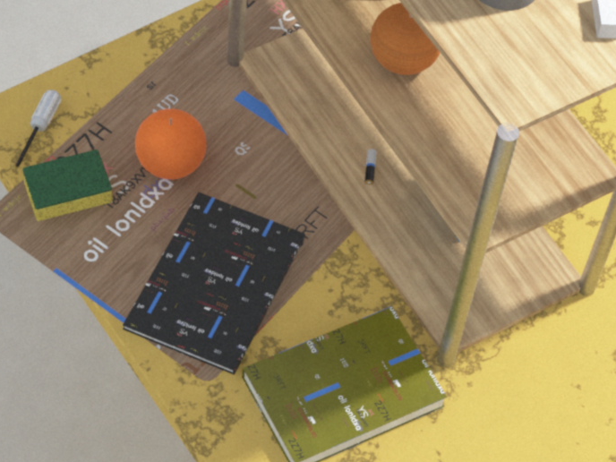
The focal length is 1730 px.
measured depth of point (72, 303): 2.6 metres
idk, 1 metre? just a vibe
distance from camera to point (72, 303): 2.6 metres
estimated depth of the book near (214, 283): 1.9 metres
